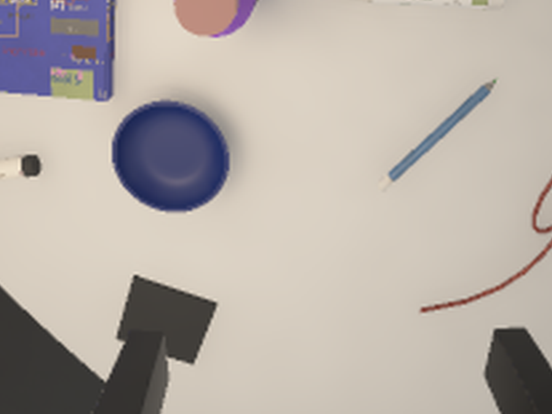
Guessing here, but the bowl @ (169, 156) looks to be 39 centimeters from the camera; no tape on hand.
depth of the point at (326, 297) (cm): 46.9
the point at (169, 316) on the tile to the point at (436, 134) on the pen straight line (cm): 25.5
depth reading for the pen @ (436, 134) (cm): 39.6
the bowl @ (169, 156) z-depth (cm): 41.3
